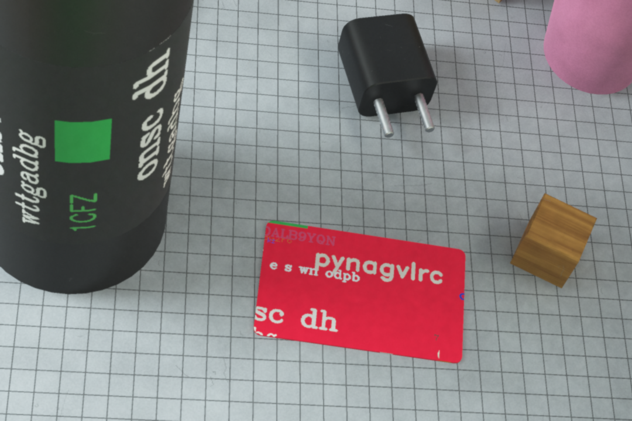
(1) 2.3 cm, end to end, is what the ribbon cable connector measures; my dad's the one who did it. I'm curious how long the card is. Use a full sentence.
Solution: The overall length of the card works out to 8.6 cm.
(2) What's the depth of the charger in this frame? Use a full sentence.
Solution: The charger is at a depth of 61.2 cm.
